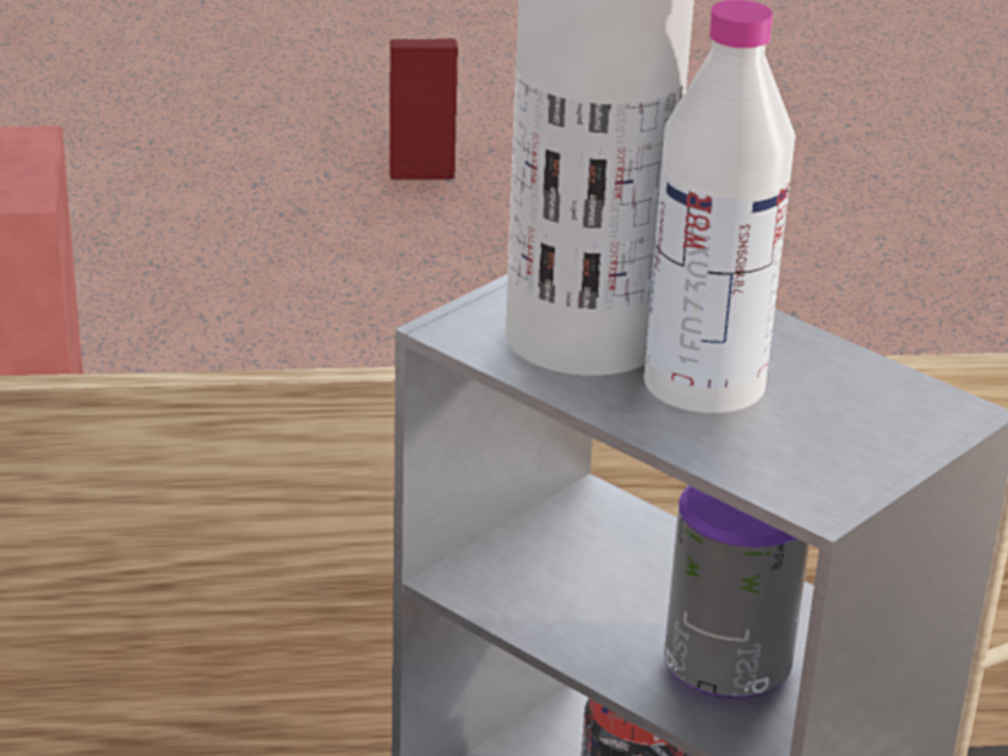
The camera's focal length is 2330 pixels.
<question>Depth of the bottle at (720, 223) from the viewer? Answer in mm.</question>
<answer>1167 mm, roughly.</answer>
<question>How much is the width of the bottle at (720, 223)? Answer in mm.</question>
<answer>Around 64 mm, I'd say.</answer>
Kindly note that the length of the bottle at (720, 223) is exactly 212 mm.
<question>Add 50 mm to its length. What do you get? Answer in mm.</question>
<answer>That would be 262 mm.</answer>
